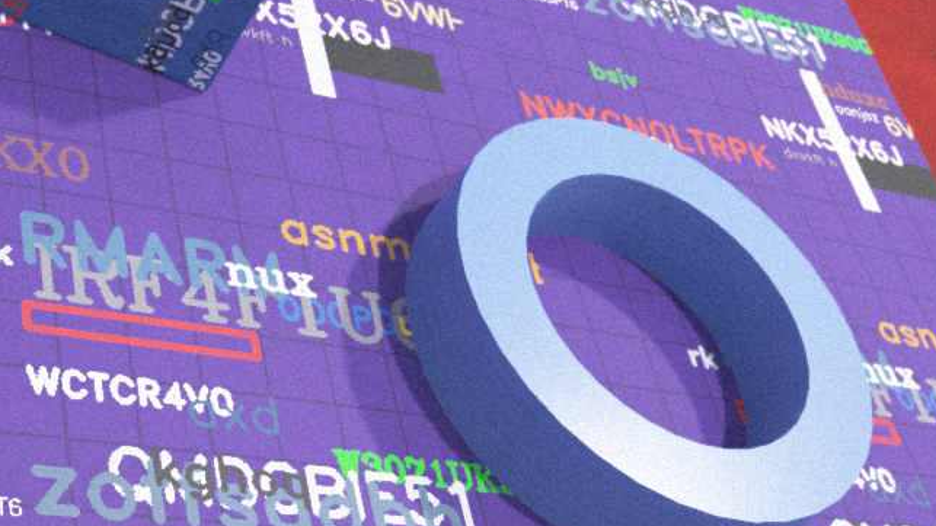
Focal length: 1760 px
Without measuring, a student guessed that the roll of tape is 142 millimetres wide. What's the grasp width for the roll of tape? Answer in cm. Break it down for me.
Distance from the camera ≈ 38.3 cm
Endpoints: (460, 175), (808, 524)
Apparent size = √((808 − 460)² + (524 − 175)²) = 493 px
True size = distance from the camera × apparent size ÷ focal length = 38.3 × 493 ÷ 1760 = 10.7 cm
